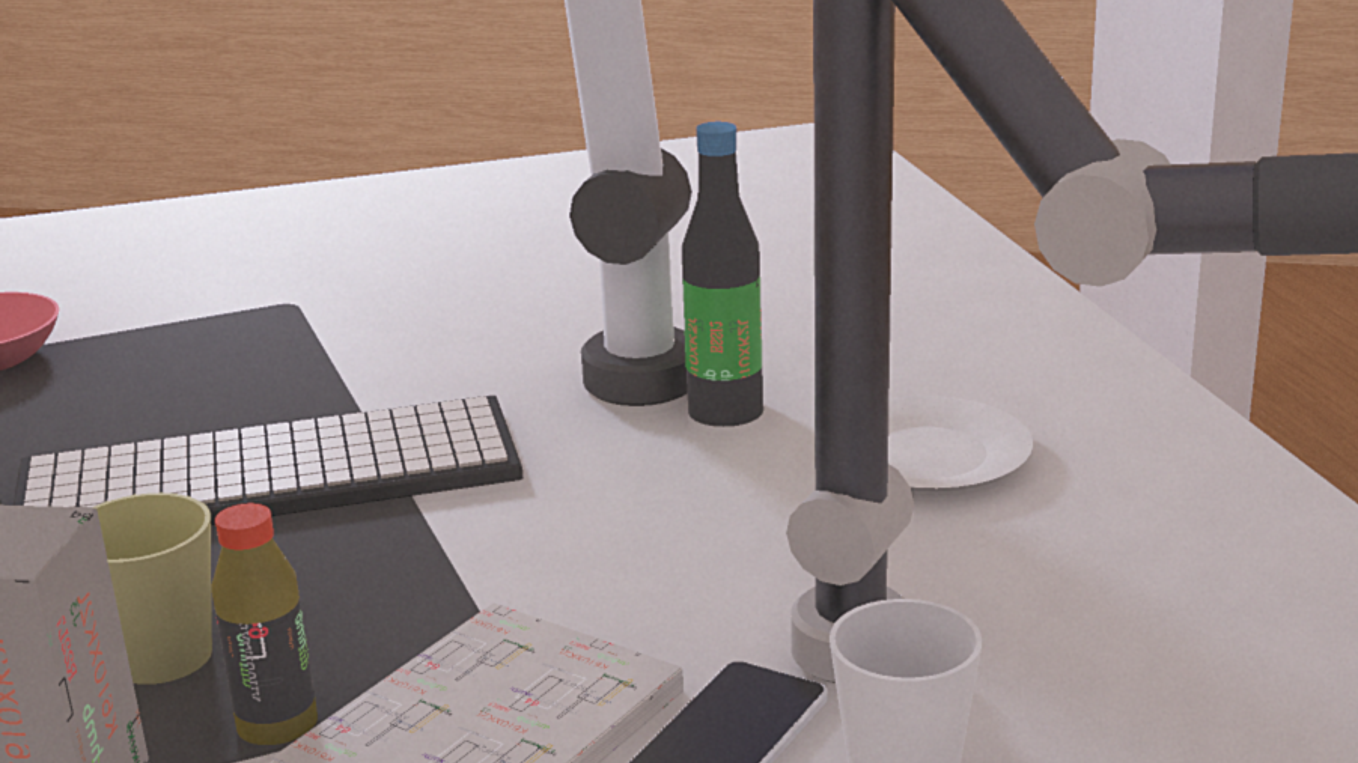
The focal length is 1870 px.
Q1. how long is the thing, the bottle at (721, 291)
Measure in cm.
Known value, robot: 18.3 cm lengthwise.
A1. 18.3 cm.

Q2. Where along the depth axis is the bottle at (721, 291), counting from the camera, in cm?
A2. ~108.9 cm.

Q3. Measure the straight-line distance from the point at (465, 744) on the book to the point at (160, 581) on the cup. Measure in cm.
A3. ~16.8 cm.

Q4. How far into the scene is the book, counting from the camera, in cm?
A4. ~82 cm.

